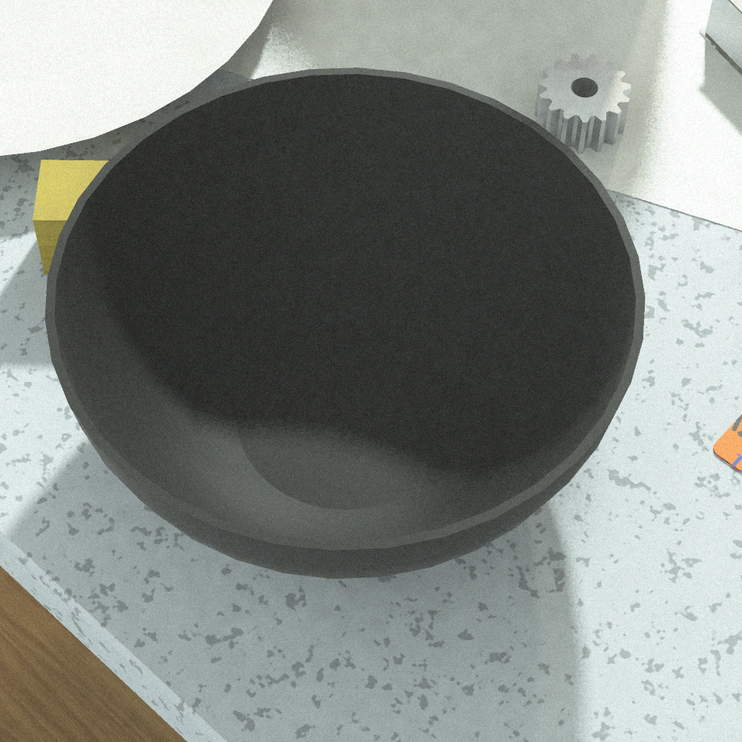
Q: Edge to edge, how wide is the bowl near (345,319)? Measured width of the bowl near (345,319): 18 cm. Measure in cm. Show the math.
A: Actual size ≈ 18.0 cm (given)
Answer: 18.0 cm
